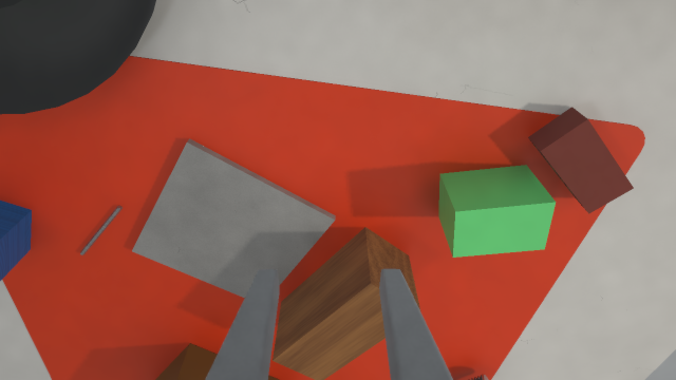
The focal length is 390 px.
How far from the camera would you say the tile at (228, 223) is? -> 25.7 centimetres.
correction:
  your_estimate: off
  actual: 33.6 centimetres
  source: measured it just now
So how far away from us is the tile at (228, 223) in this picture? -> 33.6 centimetres.
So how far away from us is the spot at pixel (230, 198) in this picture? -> 32.2 centimetres.
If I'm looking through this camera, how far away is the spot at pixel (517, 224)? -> 27.9 centimetres.
